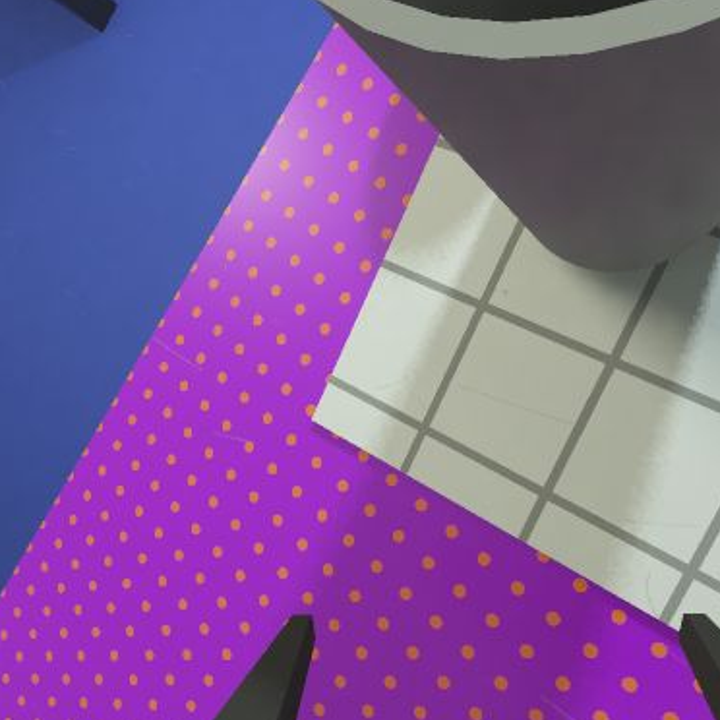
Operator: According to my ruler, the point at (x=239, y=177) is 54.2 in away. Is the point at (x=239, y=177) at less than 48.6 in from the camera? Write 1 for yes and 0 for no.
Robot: 0
